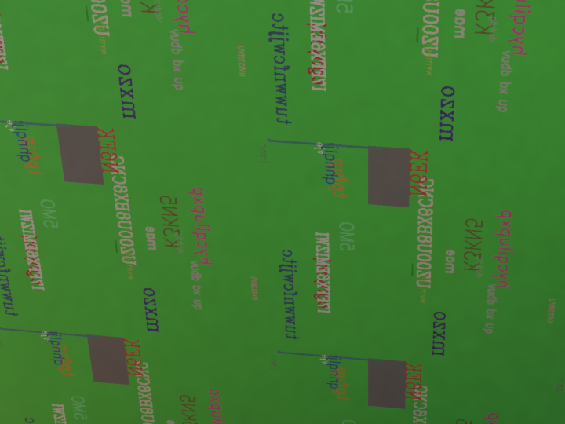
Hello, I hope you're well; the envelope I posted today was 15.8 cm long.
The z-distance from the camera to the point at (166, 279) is 62.8 cm.
